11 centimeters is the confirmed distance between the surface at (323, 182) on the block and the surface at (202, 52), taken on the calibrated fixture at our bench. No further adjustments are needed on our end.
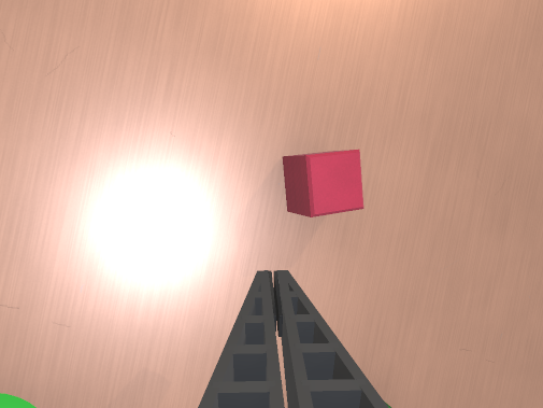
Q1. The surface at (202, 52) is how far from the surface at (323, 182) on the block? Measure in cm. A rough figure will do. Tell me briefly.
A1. You said it's 11 centimeters.

